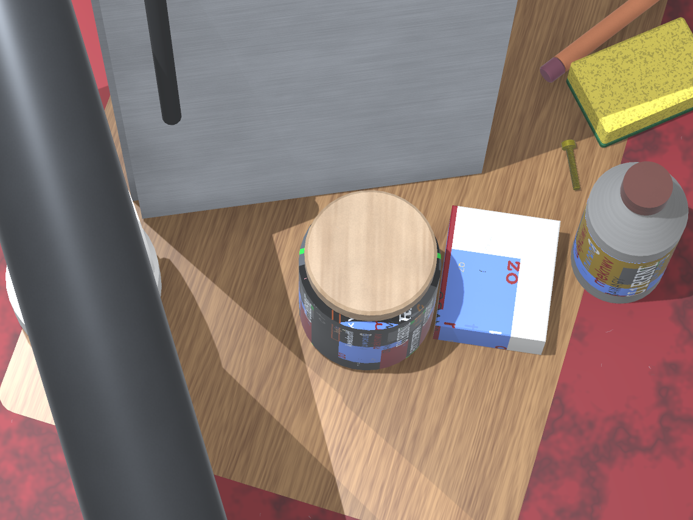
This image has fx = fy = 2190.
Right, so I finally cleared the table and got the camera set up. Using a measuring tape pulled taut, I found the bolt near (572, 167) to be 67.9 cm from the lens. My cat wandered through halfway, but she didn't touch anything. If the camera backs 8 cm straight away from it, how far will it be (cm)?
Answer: 75.9
